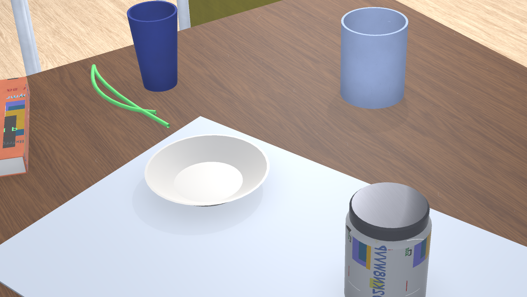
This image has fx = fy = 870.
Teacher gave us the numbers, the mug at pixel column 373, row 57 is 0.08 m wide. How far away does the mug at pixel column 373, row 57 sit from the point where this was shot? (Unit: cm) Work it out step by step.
Actual size ≈ 8.0 cm (from the question)
Edges: (340, 57), (405, 58)
Size in pixels = √((405 − 340)² + (58 − 57)²) = 65 px
Distance = focal length × actual size ÷ size in pixels = 870 × 8.0 ÷ 65 = 107.1 cm
